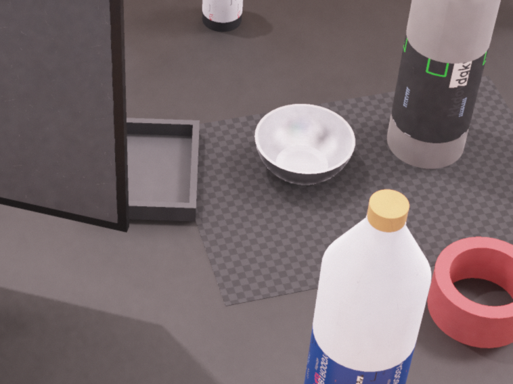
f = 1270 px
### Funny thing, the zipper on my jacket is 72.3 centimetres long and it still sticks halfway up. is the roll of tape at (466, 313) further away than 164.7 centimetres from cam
nope

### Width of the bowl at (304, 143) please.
10.8 centimetres

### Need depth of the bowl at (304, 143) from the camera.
144.3 centimetres

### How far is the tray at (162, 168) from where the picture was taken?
141.6 centimetres

